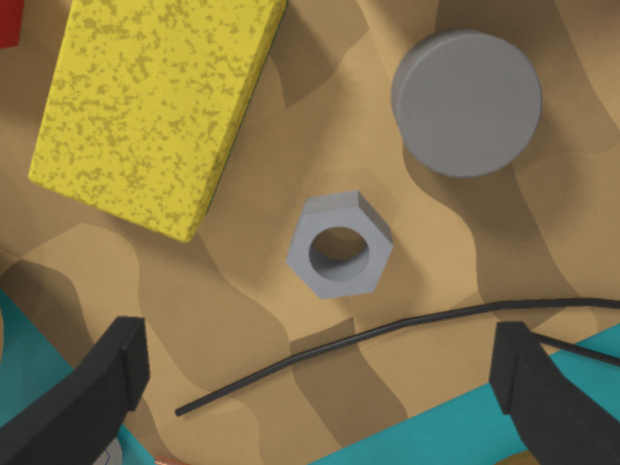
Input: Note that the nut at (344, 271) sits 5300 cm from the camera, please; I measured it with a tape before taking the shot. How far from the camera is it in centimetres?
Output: 5300 cm can't be right. It looks like about 24.5 cm.
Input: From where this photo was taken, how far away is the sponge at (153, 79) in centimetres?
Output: 19.8 cm.
